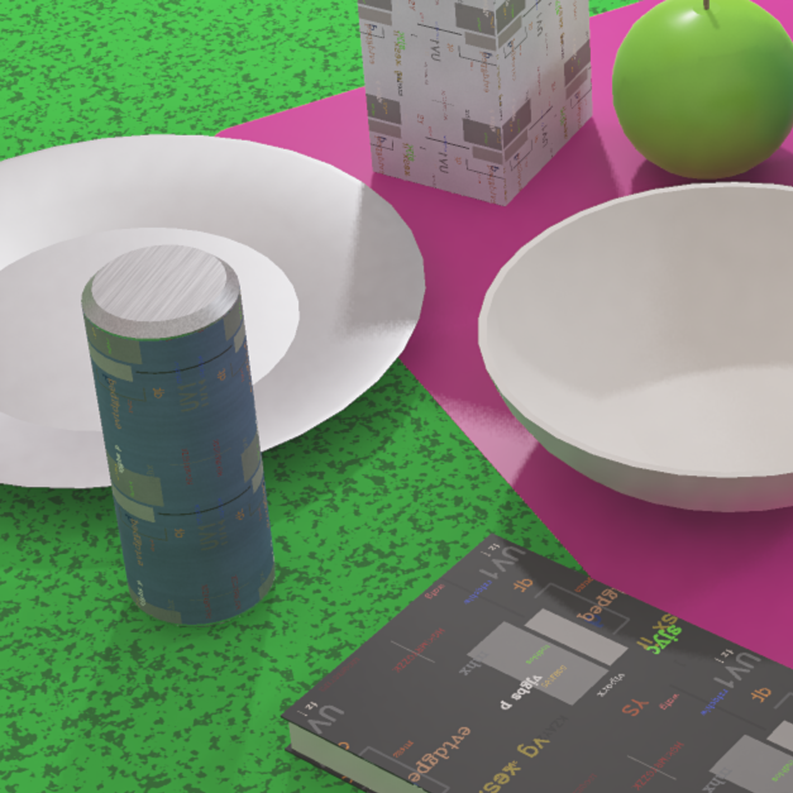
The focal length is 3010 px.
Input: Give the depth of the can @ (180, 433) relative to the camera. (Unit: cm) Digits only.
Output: 101.3
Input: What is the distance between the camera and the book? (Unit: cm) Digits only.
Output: 99.8
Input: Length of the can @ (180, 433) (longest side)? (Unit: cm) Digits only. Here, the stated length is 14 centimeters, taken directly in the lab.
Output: 14
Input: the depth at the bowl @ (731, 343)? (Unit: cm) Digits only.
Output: 120.1
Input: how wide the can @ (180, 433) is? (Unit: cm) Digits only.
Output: 5.3
